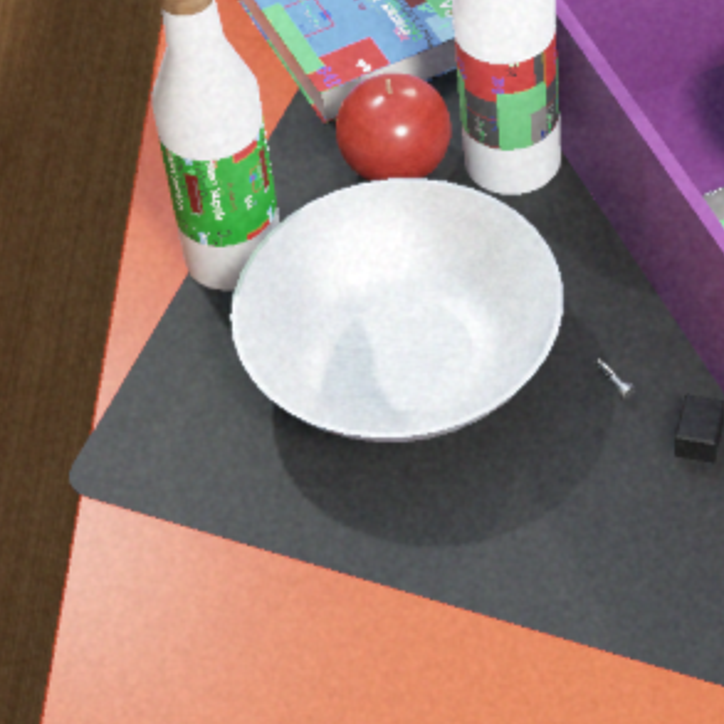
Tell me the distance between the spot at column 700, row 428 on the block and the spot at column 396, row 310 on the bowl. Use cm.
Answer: They're about 20 centimeters apart.
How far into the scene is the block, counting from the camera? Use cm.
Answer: Maybe 142 centimeters.
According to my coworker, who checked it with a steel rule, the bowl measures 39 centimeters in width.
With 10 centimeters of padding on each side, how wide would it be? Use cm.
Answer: It works out to 59 centimeters.
